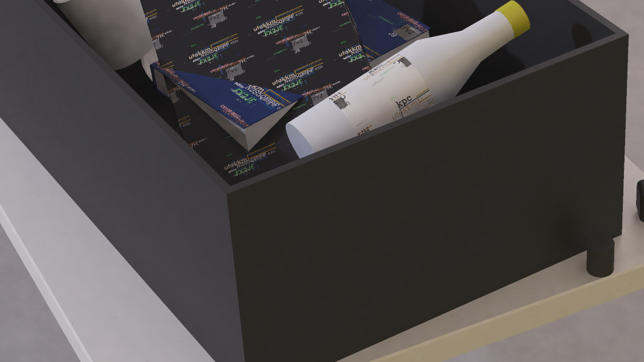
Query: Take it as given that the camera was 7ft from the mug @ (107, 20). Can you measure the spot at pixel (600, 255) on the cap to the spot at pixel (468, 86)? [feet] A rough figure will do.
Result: The distance from the spot at pixel (600, 255) on the cap to the spot at pixel (468, 86) is 1ft.
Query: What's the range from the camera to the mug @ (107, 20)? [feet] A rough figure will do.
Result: The depth at the mug @ (107, 20) is 7ft.
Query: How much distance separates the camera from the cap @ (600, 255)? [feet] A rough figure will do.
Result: The camera is separated from the cap @ (600, 255) by 6ft.
